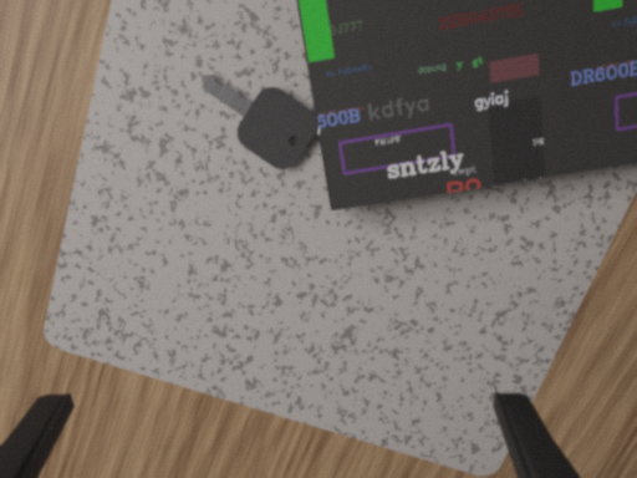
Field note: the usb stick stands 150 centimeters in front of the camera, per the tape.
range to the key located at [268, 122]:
21.3 centimeters
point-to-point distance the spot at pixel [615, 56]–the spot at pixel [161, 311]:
20.4 centimeters
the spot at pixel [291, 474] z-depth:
26 centimeters
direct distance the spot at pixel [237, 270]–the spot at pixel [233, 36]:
9.4 centimeters
